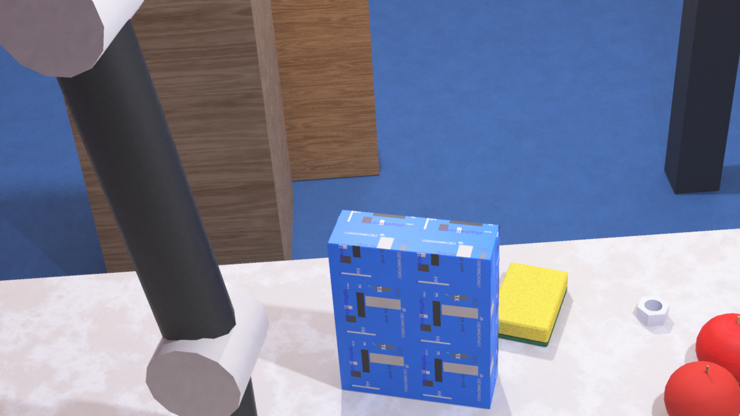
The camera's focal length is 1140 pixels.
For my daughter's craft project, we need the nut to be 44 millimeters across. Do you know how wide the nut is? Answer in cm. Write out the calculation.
Depth: about 129.6 cm
Edge pixels: (637, 309), (668, 312)
Apparent span = sqrt((668 - 637)^2 + (312 - 309)^2) = 31 px
Actual span = depth * apparent span / focal length = 129.6 * 31 / 1140 = 3.5 cm
